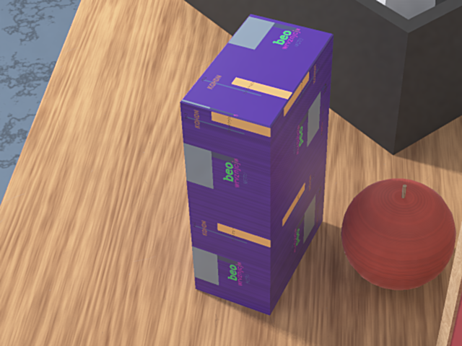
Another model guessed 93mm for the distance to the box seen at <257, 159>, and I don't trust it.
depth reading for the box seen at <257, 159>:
550mm
